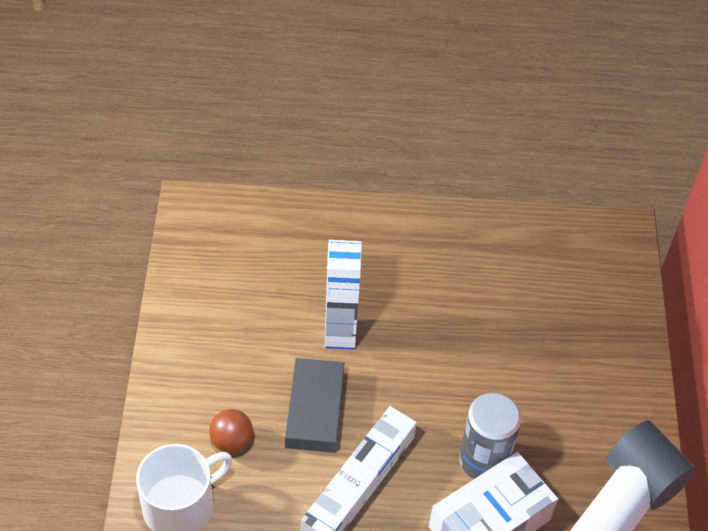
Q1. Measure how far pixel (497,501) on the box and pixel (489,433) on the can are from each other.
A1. About 0.09 m

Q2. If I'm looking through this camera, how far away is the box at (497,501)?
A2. About 1.65 m

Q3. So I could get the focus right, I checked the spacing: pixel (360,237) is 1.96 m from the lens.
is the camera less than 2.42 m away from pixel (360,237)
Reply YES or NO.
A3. YES

